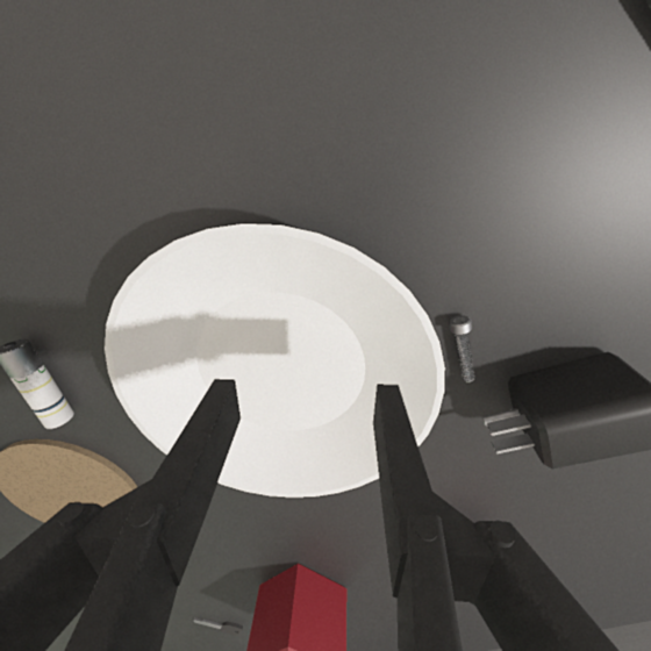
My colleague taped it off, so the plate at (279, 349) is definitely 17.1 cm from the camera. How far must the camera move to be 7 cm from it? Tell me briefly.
Going by the figure you gave, it's 10.1 cm.

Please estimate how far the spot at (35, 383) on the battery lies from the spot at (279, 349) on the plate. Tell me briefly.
Straight line: 13.6 cm.

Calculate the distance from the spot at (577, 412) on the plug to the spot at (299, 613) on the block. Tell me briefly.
It comes to 24.7 cm.

